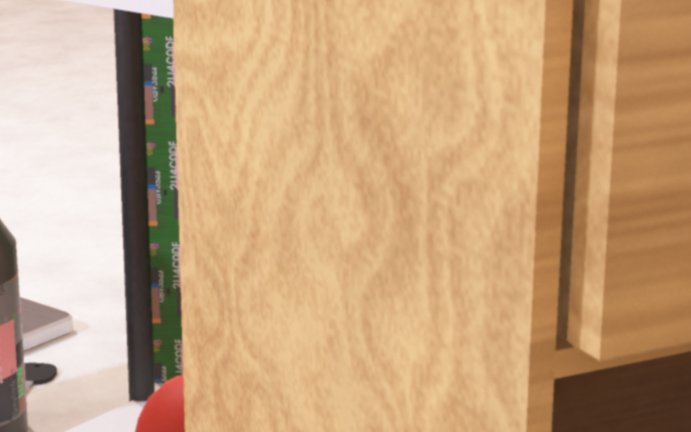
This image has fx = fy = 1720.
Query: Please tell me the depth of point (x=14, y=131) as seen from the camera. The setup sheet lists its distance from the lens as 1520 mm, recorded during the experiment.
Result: 1520 mm
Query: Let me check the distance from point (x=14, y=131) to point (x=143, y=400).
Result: 625 mm
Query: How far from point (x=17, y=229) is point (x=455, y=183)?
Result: 927 mm
